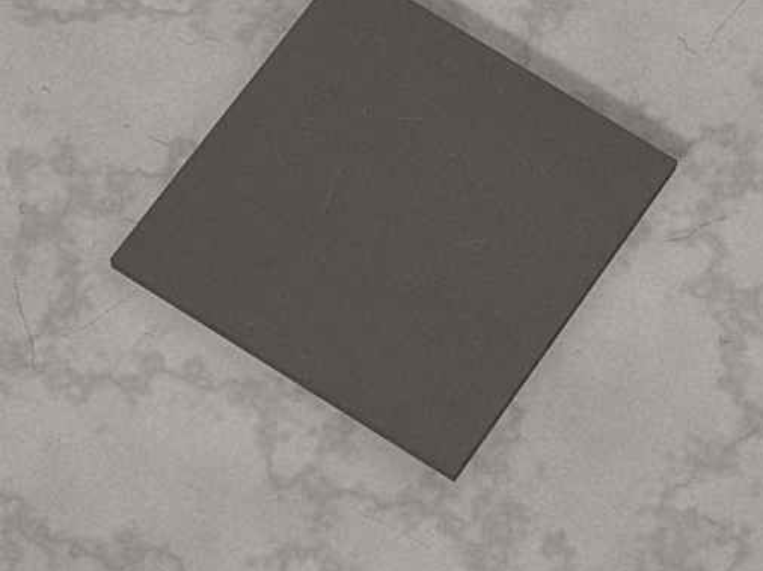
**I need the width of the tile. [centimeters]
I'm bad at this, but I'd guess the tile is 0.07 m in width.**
Approx. 6.9 centimetres.

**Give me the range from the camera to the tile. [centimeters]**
Approx. 57.4 centimetres.

